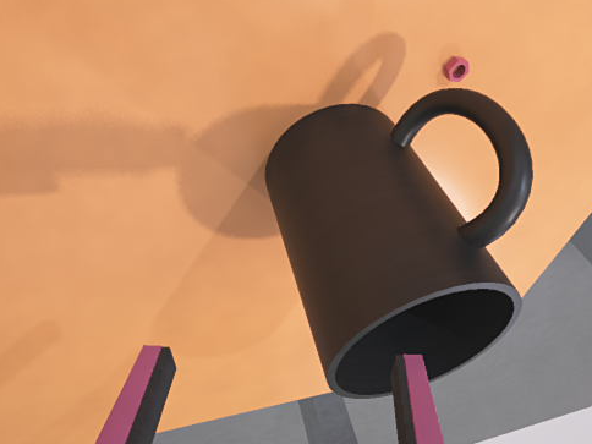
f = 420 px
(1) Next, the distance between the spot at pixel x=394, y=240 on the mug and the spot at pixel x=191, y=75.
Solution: 0.1 m
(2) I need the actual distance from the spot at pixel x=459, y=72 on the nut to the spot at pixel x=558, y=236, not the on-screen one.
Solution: 0.209 m
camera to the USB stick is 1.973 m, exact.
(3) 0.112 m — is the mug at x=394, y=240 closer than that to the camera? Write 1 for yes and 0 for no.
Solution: 0
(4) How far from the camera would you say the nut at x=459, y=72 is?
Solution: 0.189 m
